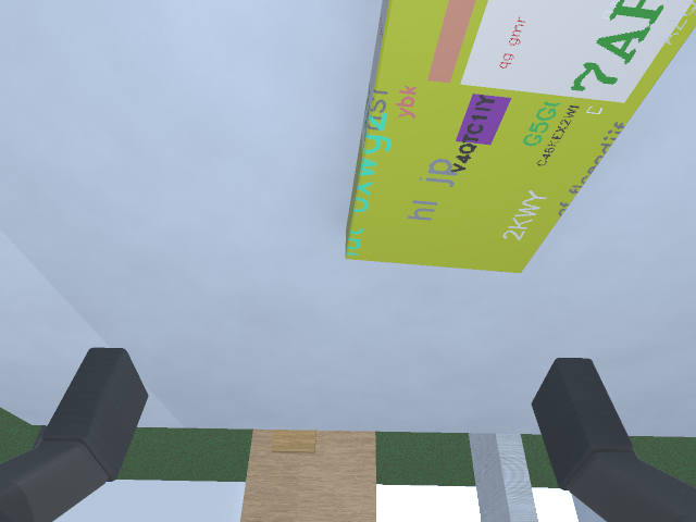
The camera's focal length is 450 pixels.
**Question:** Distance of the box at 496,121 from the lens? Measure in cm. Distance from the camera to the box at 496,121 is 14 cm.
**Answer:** Using the given value, 14 cm.

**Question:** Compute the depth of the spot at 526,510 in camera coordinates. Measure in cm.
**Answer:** It's 154.9 cm away.

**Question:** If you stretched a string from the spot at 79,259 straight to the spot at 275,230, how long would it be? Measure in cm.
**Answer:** Straight line: 10.7 cm.

